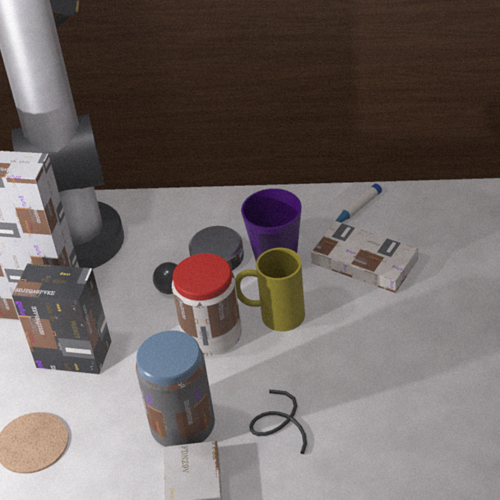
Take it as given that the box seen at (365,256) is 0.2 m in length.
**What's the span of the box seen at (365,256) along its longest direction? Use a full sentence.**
The true length of the box seen at (365,256), not its pixel size, is 0.2 m.

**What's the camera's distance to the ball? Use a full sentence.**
Relative to the camera, the ball sits at a depth of 2.2 m.

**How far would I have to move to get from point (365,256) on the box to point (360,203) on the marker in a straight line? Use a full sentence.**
A string stretched from point (365,256) on the box to point (360,203) on the marker would measure 0.18 m.

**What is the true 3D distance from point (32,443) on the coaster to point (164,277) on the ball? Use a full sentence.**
In the real scene, point (32,443) on the coaster and point (164,277) on the ball are separated by 0.43 m, point to point.

